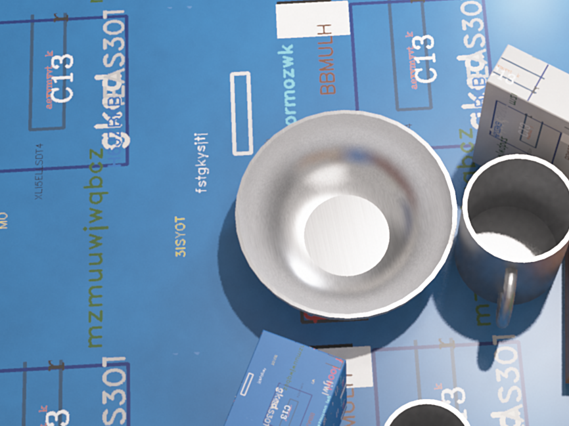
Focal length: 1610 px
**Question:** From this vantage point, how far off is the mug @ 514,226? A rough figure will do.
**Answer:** Approximately 1.4 meters.

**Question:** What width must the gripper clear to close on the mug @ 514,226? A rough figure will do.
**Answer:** Approximately 0.1 meters.

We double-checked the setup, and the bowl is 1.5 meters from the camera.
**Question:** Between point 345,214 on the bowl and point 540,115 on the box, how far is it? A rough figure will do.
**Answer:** Approximately 0.2 meters.

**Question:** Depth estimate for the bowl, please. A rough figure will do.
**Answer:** 1.5 meters.

